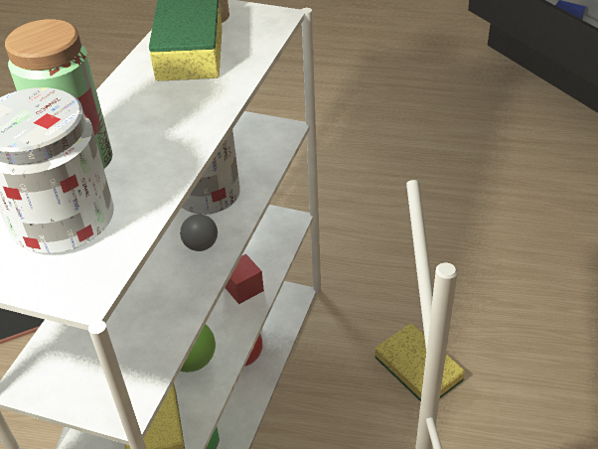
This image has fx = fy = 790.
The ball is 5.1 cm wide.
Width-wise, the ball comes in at 5.1 cm.
